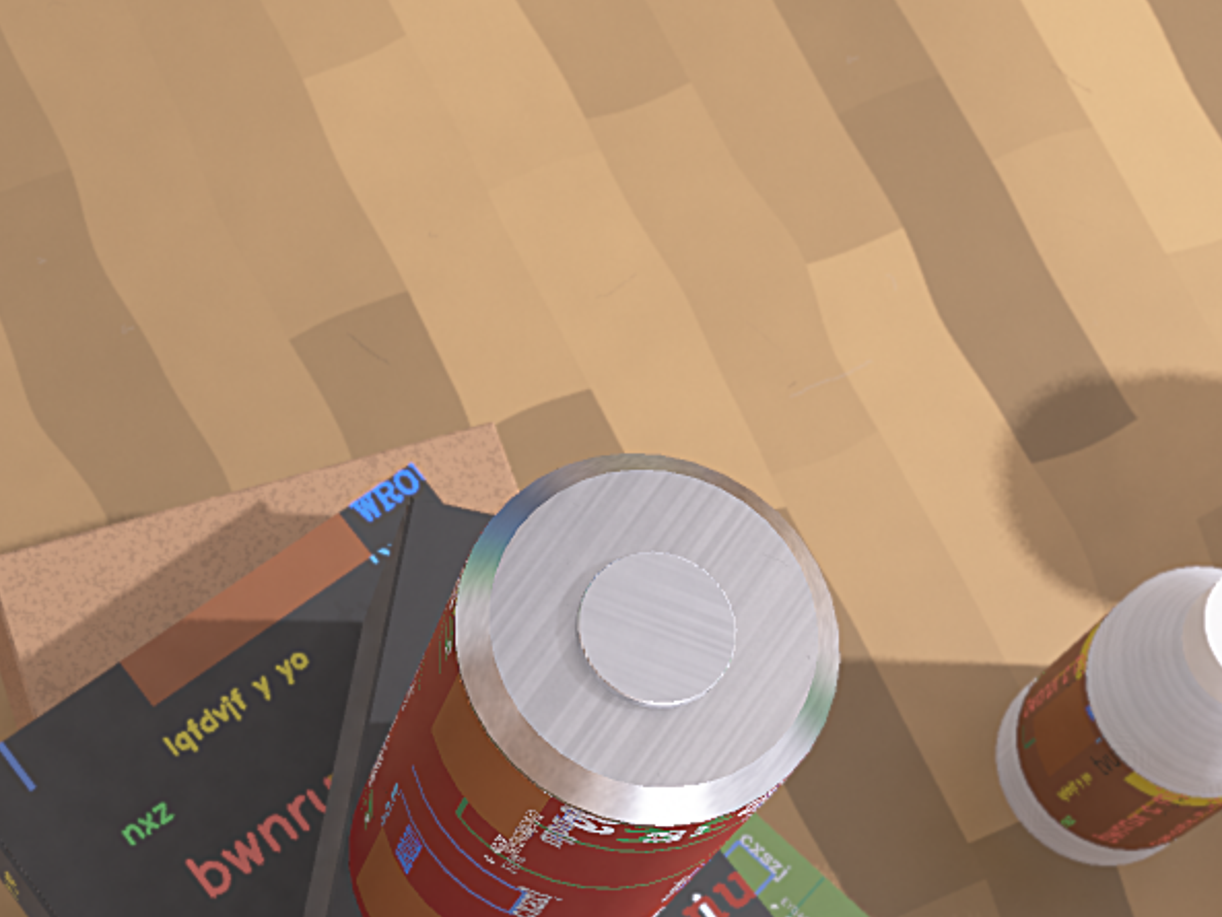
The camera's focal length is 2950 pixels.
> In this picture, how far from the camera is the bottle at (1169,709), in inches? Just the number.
25.3
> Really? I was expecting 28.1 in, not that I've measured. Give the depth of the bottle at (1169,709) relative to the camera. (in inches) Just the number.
25.3
